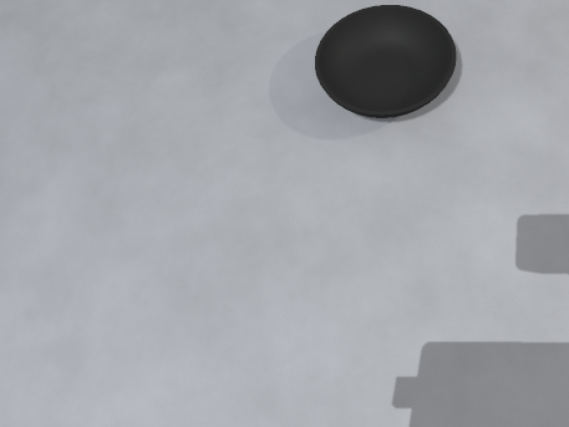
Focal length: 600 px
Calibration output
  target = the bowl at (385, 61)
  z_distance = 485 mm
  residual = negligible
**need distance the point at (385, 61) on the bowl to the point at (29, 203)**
roughly 308 mm

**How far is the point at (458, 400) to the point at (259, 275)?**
roughly 153 mm

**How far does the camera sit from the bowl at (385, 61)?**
485 mm

